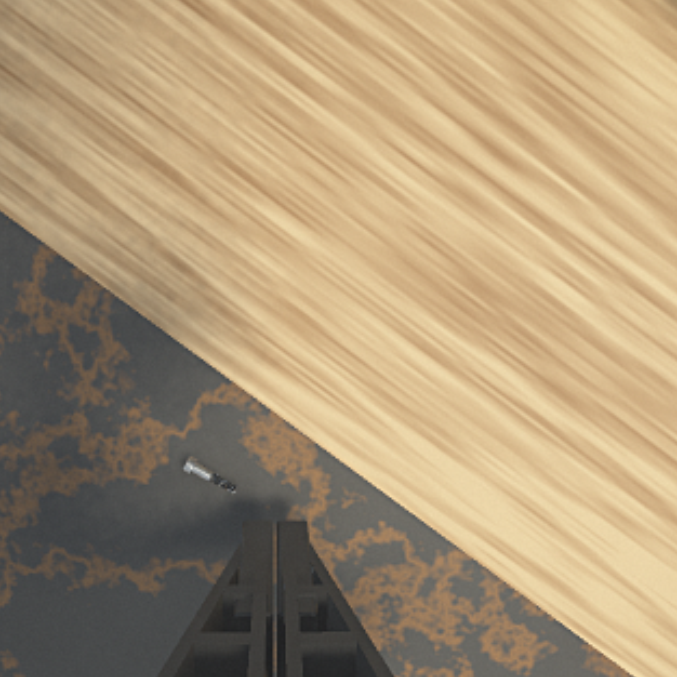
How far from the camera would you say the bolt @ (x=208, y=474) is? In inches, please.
5.7
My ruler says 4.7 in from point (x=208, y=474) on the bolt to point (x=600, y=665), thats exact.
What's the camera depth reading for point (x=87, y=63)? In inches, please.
5.3
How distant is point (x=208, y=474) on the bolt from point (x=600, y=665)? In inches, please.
4.7
